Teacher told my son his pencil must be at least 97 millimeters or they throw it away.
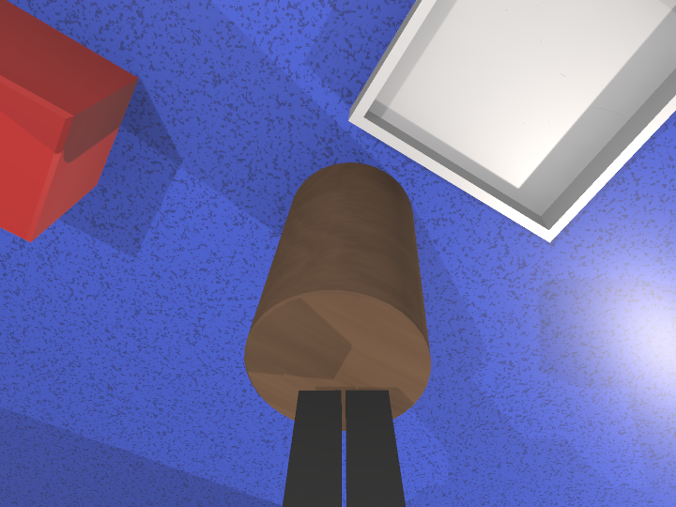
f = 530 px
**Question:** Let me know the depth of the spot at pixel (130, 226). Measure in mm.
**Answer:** 227 millimeters

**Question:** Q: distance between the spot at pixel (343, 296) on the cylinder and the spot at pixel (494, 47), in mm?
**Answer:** 107 millimeters

